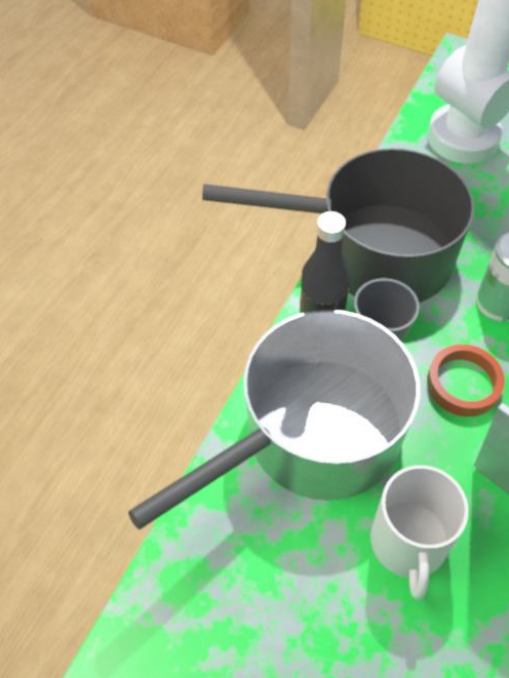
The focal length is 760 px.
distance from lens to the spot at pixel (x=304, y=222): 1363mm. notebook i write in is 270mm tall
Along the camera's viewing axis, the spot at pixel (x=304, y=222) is 1363mm out.
